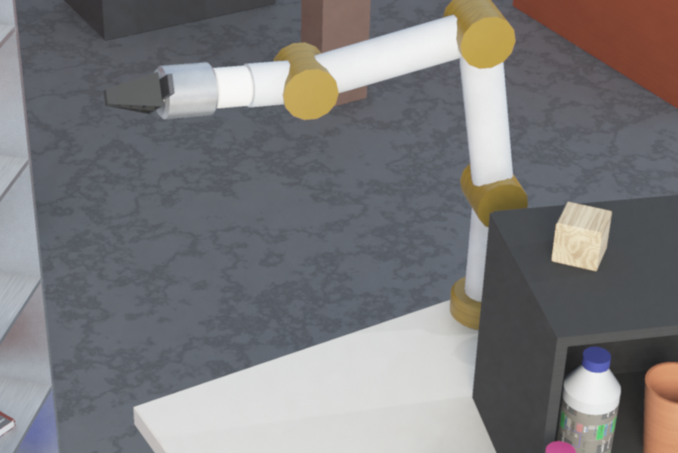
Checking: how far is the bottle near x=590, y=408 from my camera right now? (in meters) 1.6 meters
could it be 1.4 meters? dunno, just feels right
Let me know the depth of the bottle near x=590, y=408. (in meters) 1.6 meters
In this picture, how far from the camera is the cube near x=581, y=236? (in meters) 1.5 meters
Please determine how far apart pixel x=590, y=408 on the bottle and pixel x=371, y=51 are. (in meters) 0.5 meters
